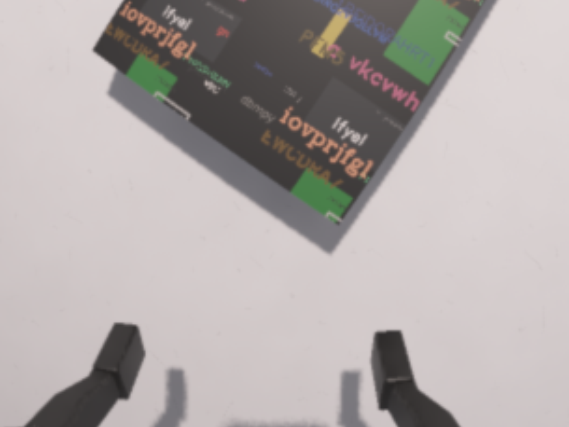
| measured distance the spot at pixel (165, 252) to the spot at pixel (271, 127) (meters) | 0.082 |
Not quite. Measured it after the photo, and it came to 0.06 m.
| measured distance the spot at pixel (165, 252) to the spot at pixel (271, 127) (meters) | 0.06 |
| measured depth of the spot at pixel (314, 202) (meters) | 0.12 |
